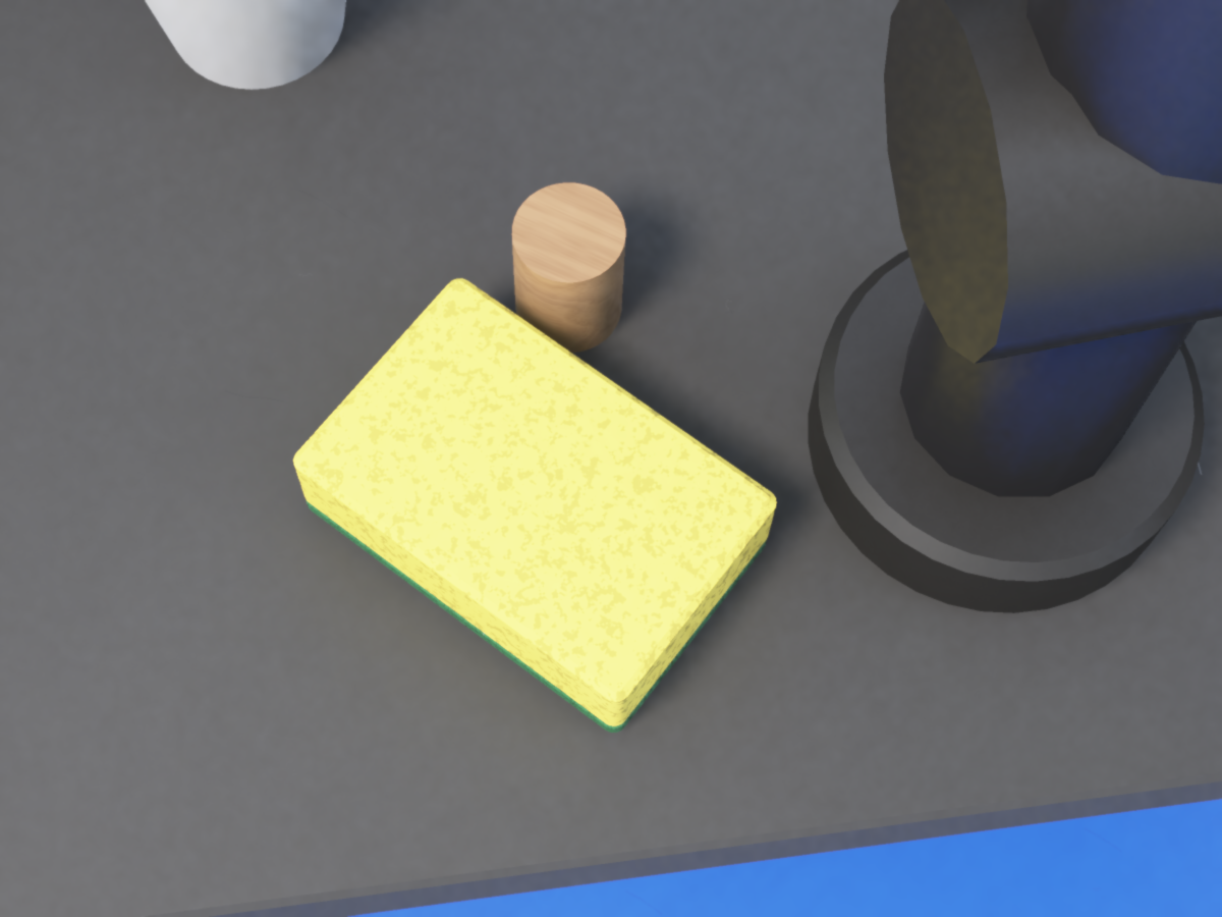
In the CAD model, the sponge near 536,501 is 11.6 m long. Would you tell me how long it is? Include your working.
11.6 m can't be right, so I'll go by the picture.
Depth: about 55.6 cm
Endpoints: (369, 373), (704, 623)
Size in the image = sqrt((704 - 369)^2 + (623 - 373)^2) = 418 px
Focal length: about 2010 px
Real size = depth * size in the image / focal length = 55.6 * 418 / 2010 = 11.6 cm
